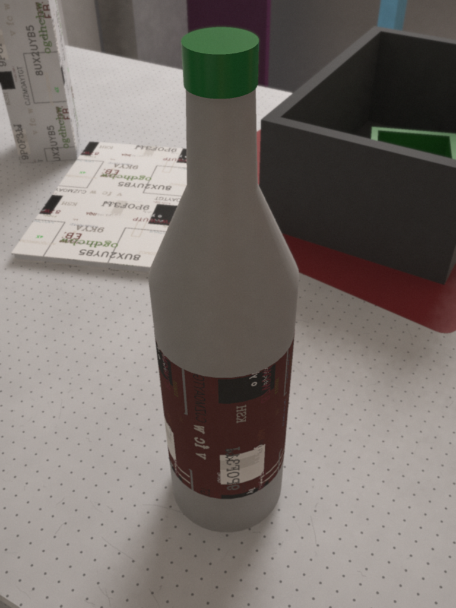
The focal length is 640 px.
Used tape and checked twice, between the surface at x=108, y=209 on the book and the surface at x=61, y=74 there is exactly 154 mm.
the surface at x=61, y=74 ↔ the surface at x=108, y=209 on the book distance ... 154 mm.
